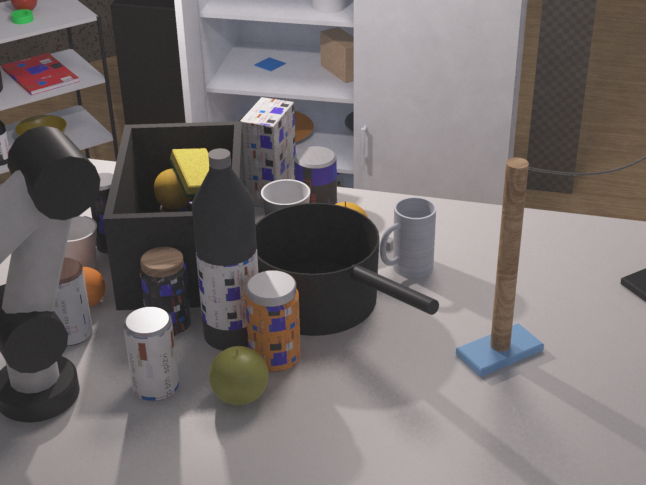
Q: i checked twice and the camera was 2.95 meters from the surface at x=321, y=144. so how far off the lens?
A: 2.95 meters
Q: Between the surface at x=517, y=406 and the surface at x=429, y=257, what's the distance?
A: 0.33 meters
